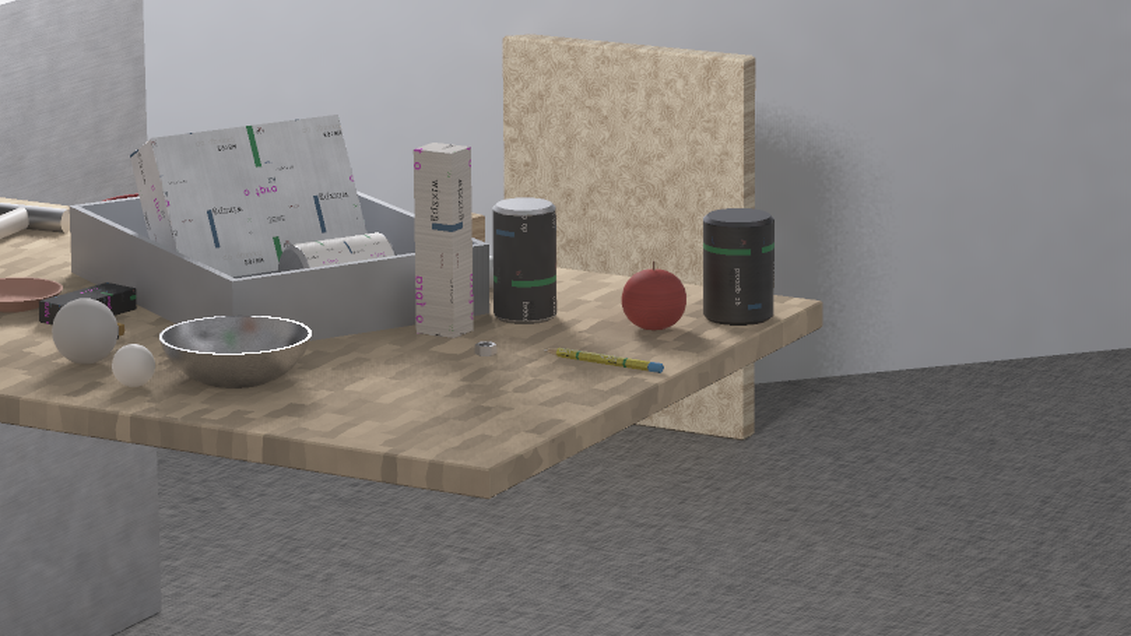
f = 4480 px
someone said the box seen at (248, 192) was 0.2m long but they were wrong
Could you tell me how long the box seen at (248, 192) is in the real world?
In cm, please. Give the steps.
Distance ≈ 480.1 cm
Edge pixels: (144, 215), (354, 185)
Apparent span = √((354 − 144)² + (215 − 185)²) = 212 px
Actual span = distance × apparent span ÷ focal length = 480.1 × 212 ÷ 4480 = 22.7 cm
